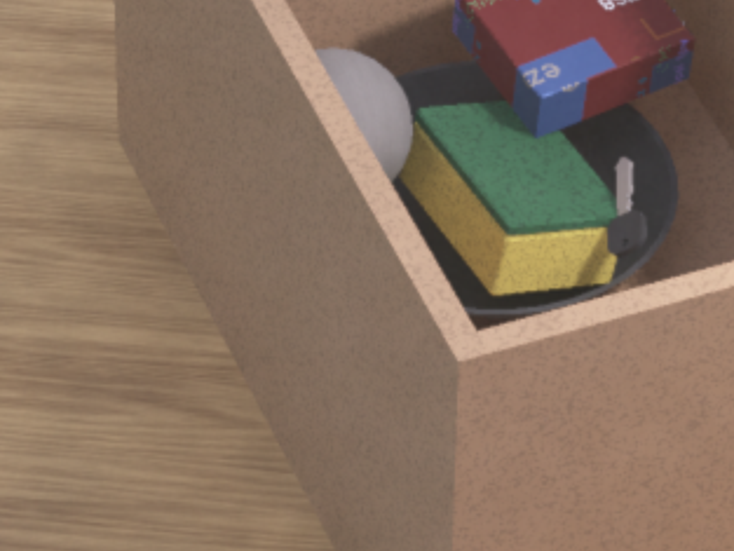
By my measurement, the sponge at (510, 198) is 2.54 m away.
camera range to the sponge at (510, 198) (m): 2.54
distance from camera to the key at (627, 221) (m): 2.54
